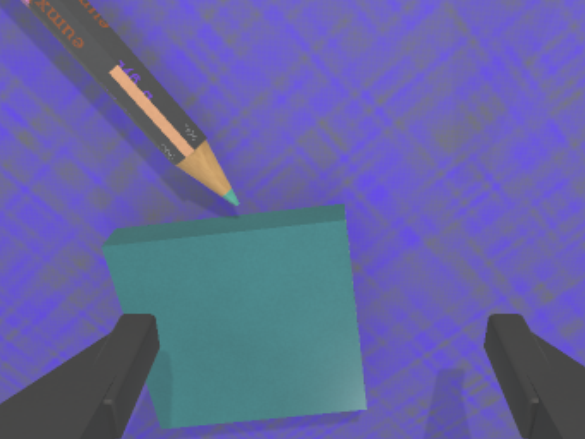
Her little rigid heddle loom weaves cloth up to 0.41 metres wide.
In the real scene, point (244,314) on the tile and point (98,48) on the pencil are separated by 0.067 metres, point to point.
